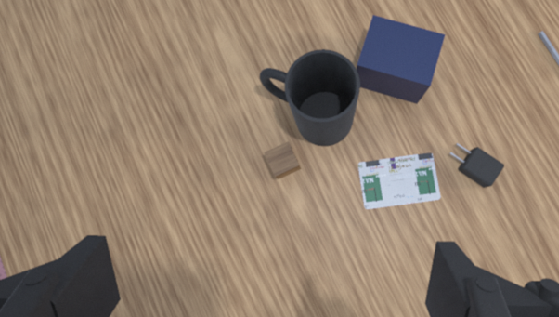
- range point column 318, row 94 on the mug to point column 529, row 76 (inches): 10
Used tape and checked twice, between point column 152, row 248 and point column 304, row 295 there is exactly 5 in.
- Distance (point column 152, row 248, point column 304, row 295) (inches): 5
